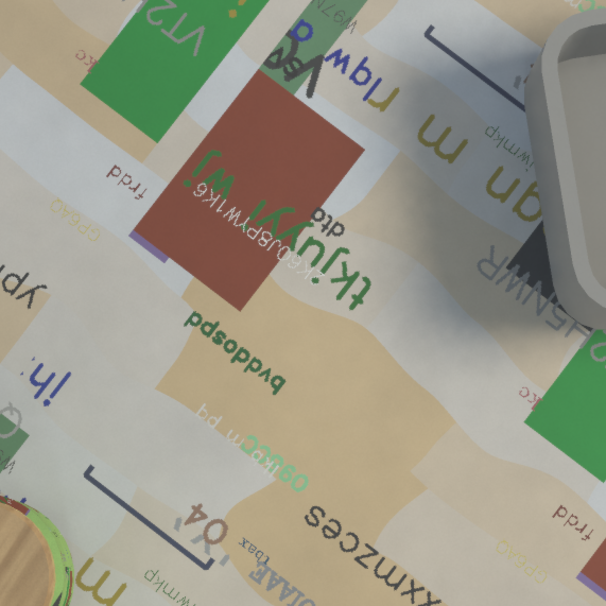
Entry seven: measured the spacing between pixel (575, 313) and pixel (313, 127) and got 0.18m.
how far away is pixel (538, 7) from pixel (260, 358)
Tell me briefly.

Straight line: 0.25m.

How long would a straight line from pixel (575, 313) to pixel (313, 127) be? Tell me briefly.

Straight line: 0.18m.

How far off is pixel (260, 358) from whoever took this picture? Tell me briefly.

The depth is 1.54m.

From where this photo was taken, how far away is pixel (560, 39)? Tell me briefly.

Depth: 1.46m.

